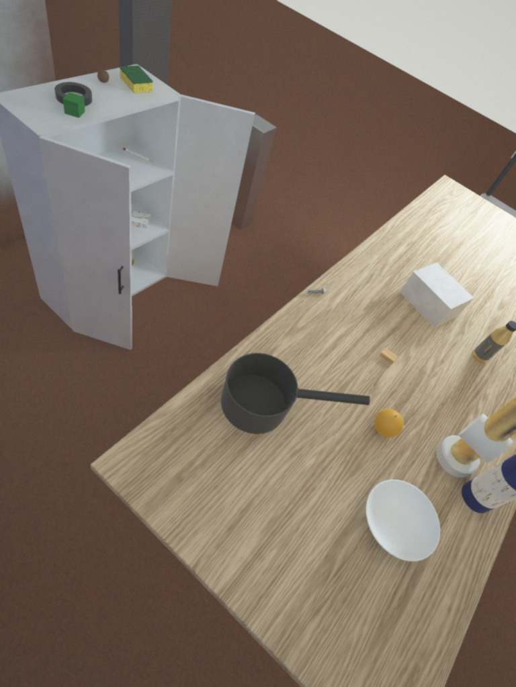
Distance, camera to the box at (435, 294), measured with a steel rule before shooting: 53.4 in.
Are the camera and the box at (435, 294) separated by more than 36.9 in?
yes

